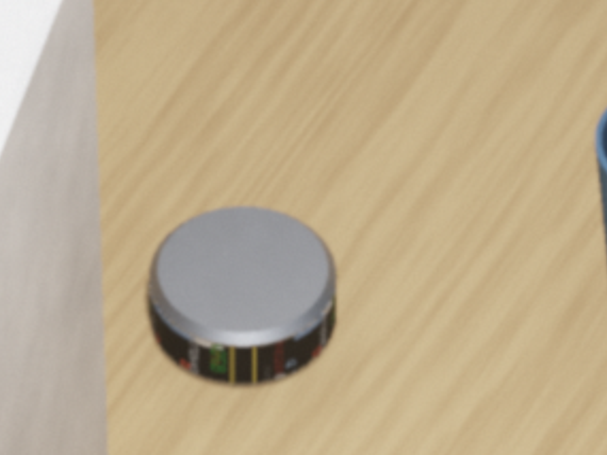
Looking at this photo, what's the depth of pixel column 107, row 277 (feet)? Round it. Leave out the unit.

8

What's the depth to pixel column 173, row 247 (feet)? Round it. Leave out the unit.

8

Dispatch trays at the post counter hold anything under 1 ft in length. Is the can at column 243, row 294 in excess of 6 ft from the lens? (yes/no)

yes

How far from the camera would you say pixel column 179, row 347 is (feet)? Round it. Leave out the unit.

8

